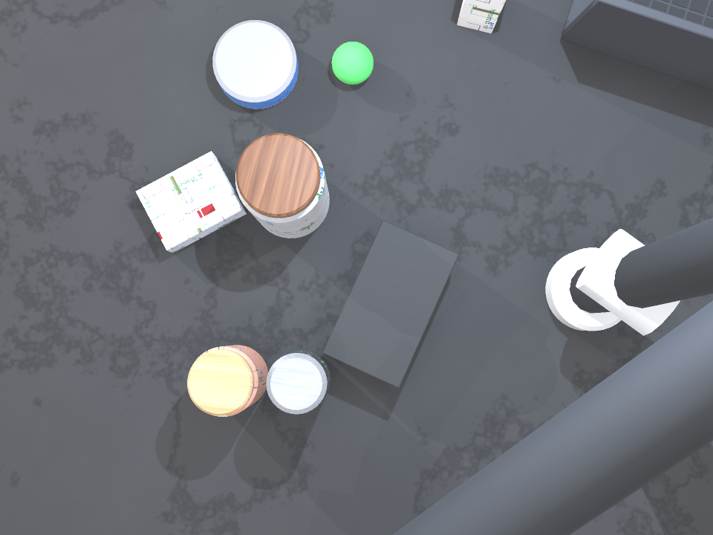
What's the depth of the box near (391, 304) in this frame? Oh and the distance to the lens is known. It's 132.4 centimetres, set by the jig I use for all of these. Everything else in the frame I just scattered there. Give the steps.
Depth ≈ 132.4 cm (as stated)
No estimate is needed, so the answer is 132.4 cm.
